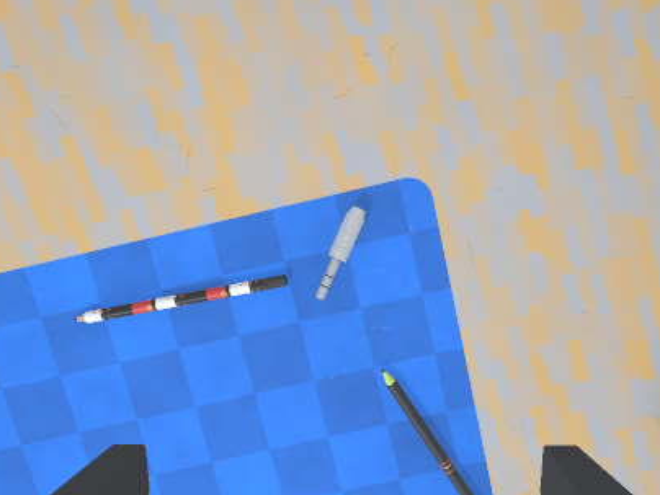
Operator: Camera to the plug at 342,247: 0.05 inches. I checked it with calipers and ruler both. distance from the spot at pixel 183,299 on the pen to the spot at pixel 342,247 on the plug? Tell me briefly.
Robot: It comes to 4.4 inches.
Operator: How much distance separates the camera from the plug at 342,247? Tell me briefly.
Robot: I think there's been a mix-up: it looks like 13.9 inches, not 0.05 inches.
